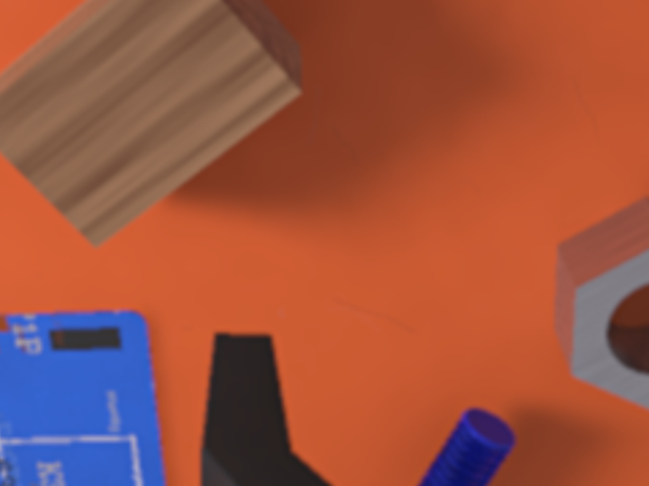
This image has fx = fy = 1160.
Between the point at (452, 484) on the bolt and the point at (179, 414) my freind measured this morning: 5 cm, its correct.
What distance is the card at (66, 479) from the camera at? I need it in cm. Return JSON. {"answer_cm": 21.6}
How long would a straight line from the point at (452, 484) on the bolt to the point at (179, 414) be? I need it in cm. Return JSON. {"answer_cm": 5}
